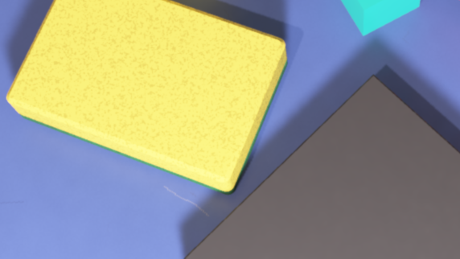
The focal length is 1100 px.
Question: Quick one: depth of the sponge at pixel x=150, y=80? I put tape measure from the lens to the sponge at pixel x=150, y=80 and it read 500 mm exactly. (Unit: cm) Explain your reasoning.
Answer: Distance from the camera: about 50.0 cm (as stated)
No estimate is needed, so the answer is 50.0 cm.
